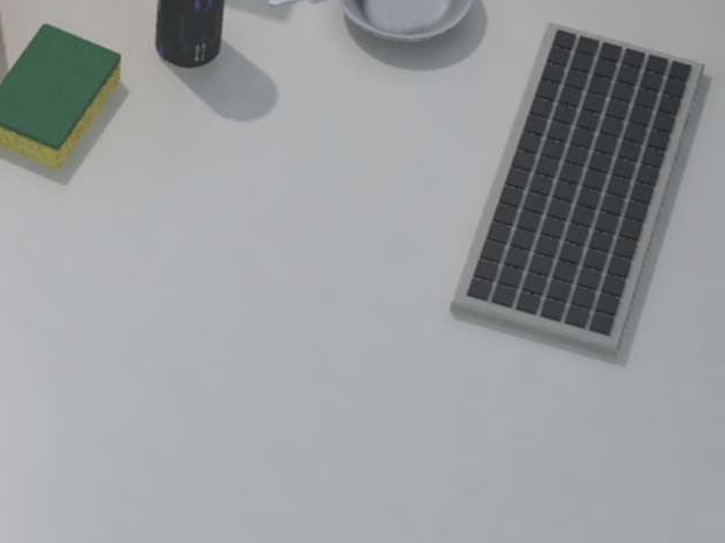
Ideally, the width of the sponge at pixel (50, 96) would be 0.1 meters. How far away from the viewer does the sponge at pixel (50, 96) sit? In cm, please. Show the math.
True size: about 7.6 cm
Edge pixels: (10, 68), (90, 123)
Size in pixels = sqrt((90 - 10)^2 + (123 - 68)^2) = 97 px
Focal length: about 3540 px
Distance from the camera = focal length * true size / size in pixels = 3540 * 7.6 / 97 = 277.4 cm
